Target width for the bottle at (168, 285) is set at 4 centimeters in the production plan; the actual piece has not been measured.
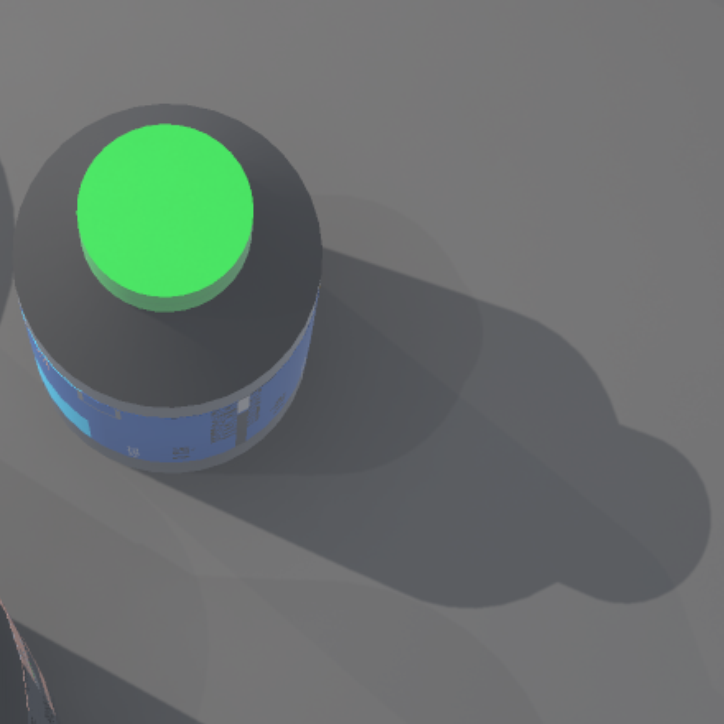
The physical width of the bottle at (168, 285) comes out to 5.4 centimeters.
